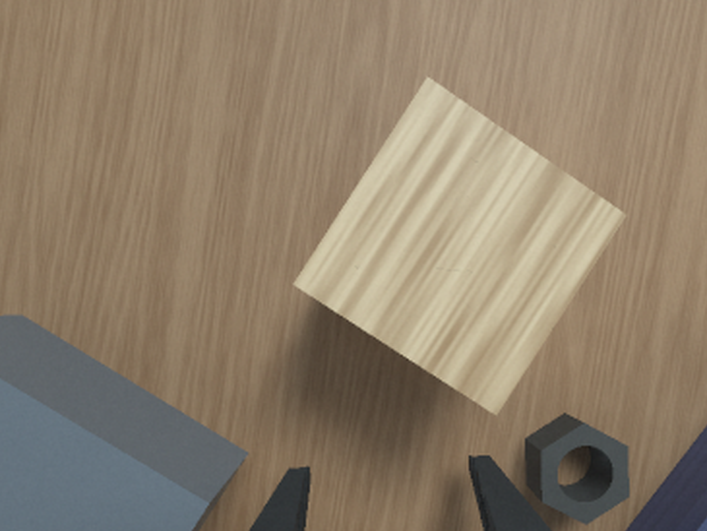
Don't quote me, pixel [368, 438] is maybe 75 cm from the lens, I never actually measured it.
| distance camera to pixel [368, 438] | 14 cm |
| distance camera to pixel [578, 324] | 14 cm |
